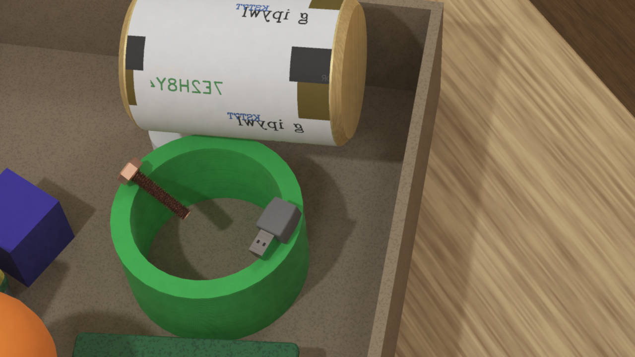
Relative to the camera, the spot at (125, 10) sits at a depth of 693 mm.
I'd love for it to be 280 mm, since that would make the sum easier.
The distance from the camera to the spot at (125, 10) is 693 mm.
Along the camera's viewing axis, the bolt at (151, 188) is 619 mm out.
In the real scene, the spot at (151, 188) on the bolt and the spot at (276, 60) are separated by 94 mm, point to point.
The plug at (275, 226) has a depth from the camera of 592 mm.
